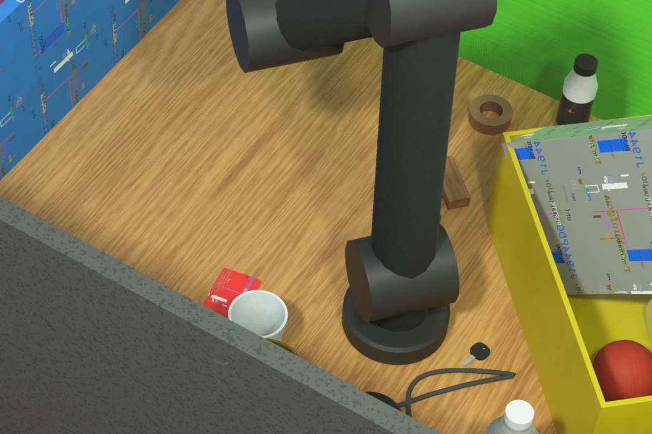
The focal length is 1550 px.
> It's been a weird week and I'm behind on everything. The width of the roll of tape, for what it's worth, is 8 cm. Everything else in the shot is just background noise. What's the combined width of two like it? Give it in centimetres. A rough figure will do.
16 cm
